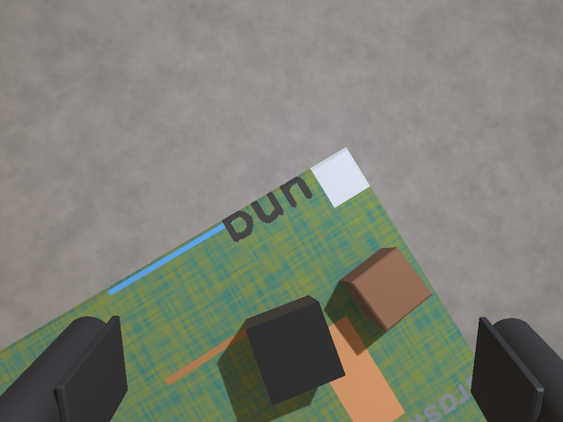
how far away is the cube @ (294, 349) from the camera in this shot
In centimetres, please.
20.2 cm
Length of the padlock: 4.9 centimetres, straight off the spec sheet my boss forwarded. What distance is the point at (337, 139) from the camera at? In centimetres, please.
99.2 cm
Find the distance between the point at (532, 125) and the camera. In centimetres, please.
102.9 cm
